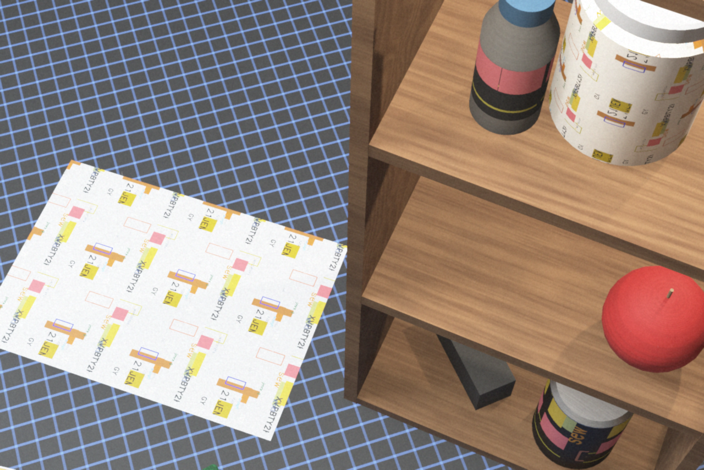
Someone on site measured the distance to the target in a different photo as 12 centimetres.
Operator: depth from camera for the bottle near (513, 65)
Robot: The distance between the lens and the bottle near (513, 65) is 66 centimetres.
